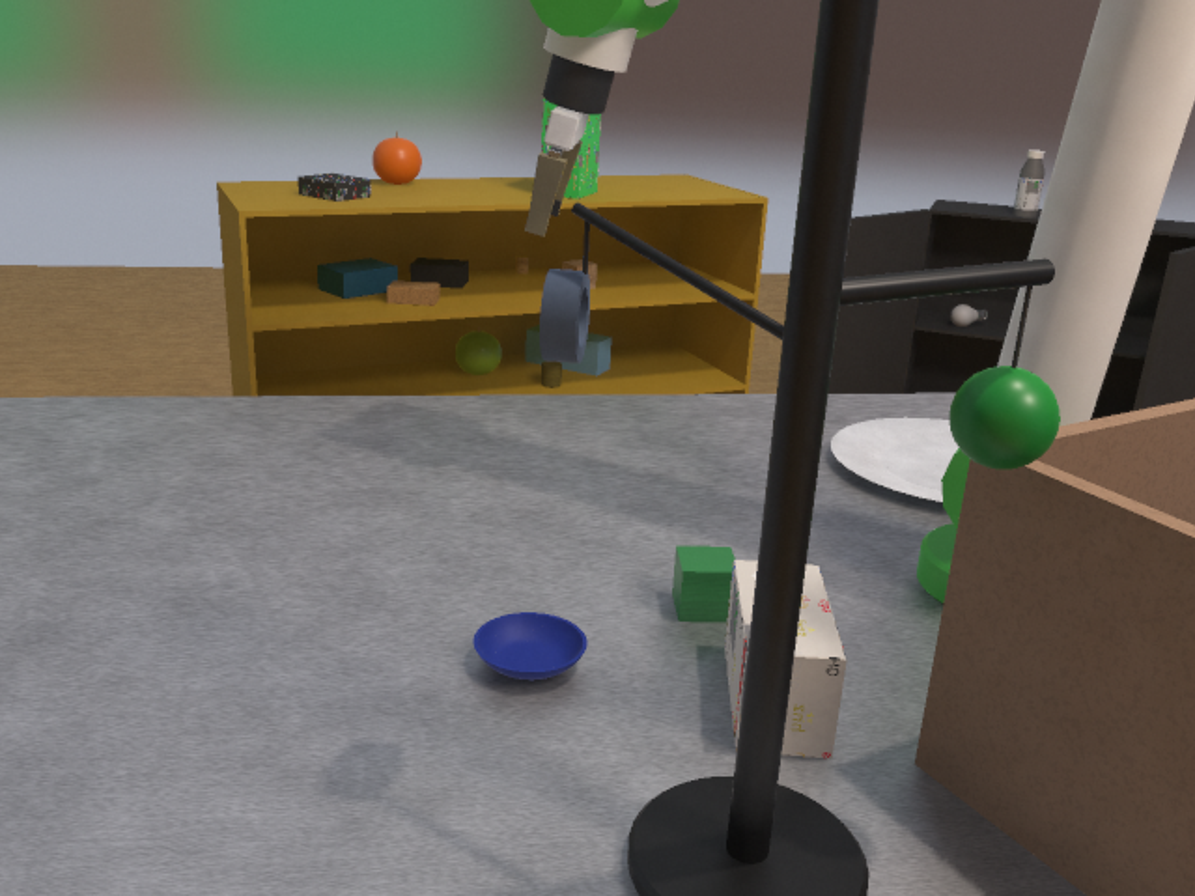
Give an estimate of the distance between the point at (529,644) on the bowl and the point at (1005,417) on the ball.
404 mm

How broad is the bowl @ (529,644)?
80 mm

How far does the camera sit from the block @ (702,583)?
851 mm

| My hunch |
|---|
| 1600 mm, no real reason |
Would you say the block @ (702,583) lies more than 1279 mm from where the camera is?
No

